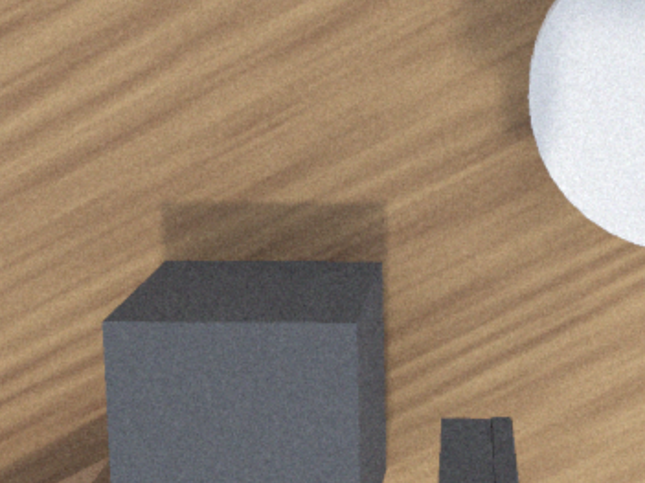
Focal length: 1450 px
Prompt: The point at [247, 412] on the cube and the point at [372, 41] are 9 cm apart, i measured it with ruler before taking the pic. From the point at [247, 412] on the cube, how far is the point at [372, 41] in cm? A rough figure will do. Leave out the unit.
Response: 9

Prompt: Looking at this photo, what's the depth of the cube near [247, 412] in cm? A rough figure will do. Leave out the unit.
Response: 30

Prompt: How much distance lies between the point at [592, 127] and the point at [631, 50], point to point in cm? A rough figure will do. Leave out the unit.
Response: 2

